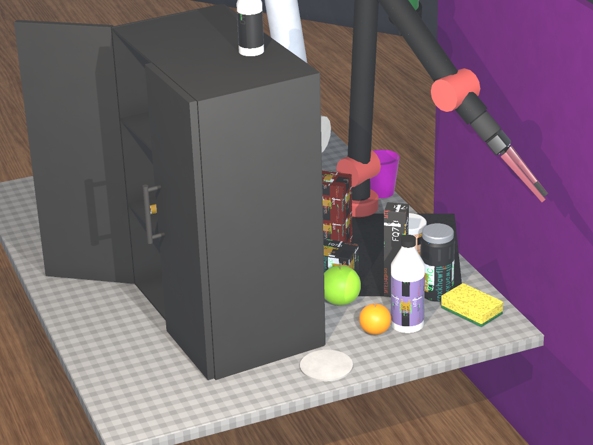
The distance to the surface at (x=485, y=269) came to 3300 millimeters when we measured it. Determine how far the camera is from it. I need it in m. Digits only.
3.3
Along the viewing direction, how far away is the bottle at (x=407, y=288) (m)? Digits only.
2.46
